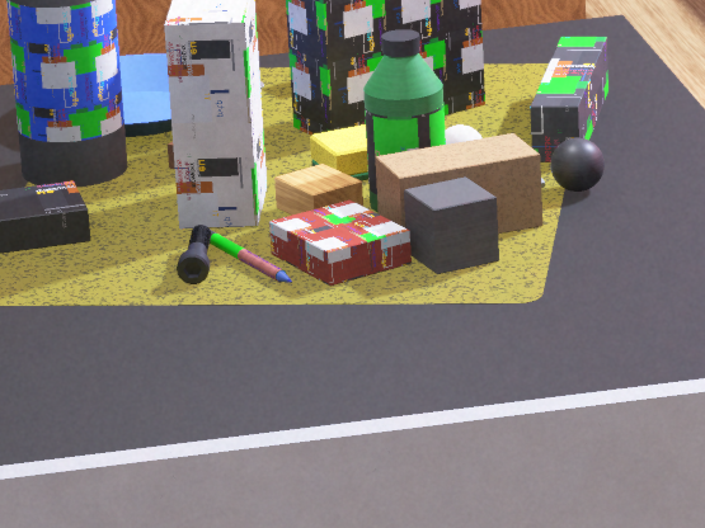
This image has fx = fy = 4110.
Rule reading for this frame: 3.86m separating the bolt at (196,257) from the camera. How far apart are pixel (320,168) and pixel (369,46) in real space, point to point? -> 0.2m
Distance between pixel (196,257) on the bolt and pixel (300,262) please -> 0.1m
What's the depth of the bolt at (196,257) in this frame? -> 3.86m
